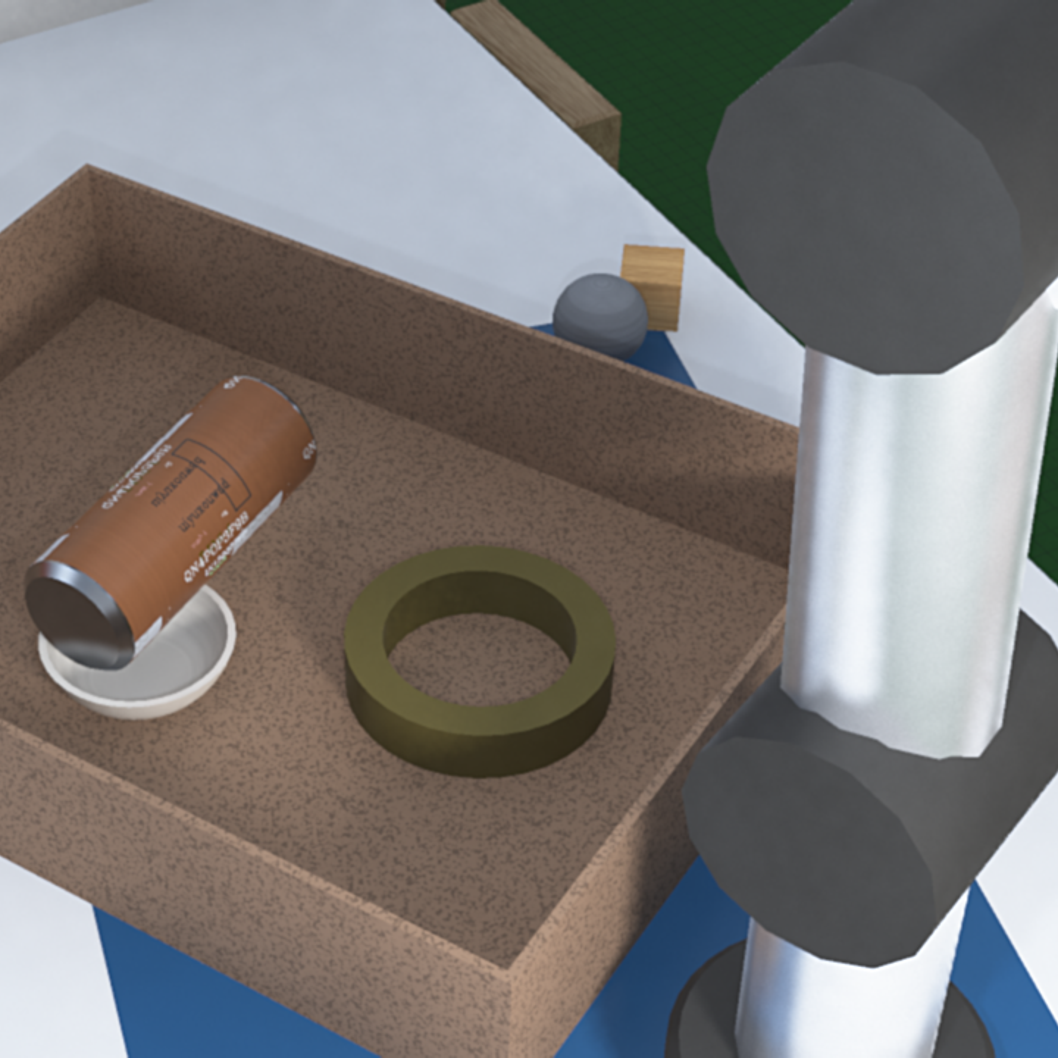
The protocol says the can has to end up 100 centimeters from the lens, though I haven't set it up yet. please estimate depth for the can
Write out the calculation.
Actual span: about 14.0 cm
Endpoints: (51, 643), (293, 401)
Span in the image = sqrt((293 - 51)^2 + (643 - 401)^2) = 342 px
Focal length: about 2600 px
Distance = focal length * actual span / span in the image = 2600 * 14.0 / 342 = 106.4 cm
